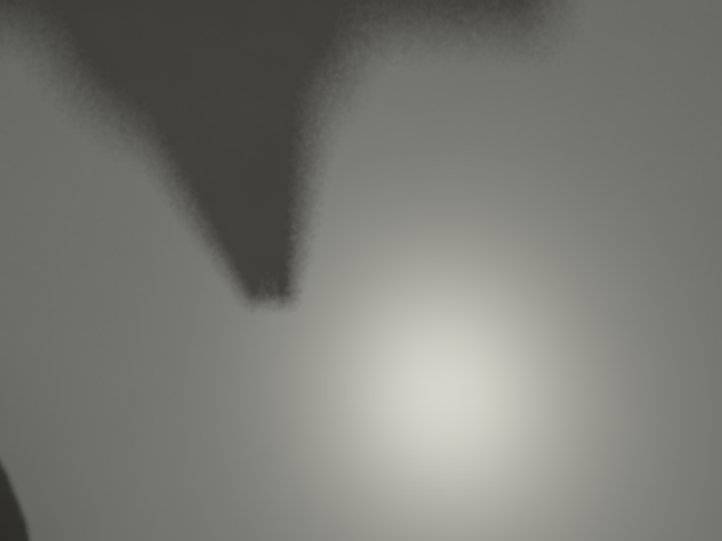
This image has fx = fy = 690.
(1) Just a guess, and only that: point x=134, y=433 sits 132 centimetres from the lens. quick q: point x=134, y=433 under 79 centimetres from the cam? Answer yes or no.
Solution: yes
